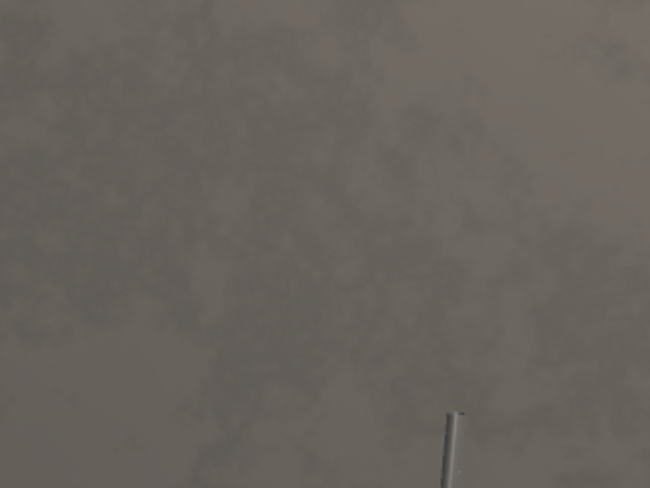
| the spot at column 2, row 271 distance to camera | 11.6 inches |
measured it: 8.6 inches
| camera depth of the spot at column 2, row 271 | 8.6 inches |
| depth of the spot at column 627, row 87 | 8.3 inches |
